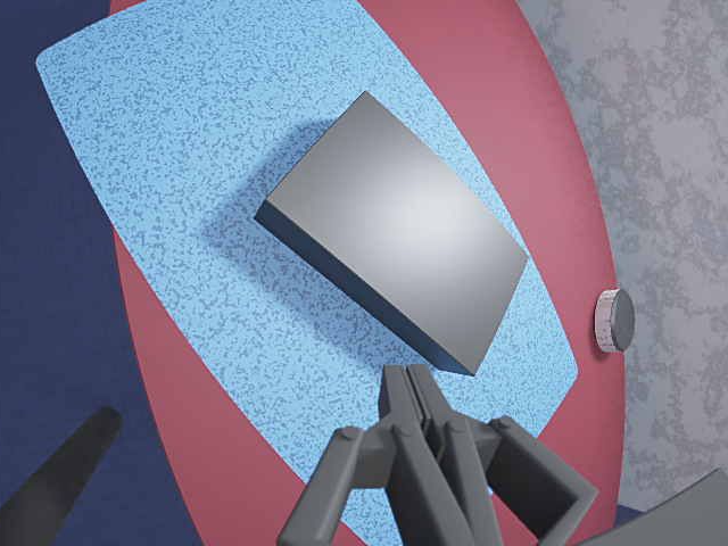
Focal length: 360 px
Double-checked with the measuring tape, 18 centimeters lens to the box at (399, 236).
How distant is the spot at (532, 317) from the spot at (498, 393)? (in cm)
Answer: 6.7
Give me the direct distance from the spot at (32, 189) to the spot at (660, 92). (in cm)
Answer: 110.1
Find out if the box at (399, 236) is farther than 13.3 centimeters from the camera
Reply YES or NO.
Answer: YES
